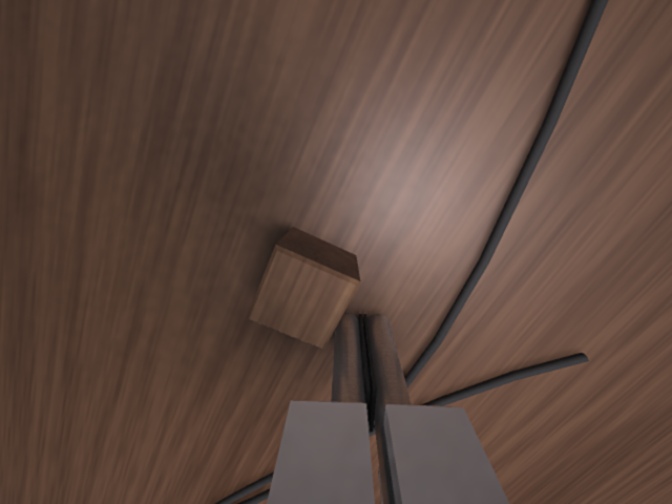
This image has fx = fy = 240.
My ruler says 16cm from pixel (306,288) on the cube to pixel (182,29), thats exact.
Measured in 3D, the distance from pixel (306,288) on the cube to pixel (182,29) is 16cm.
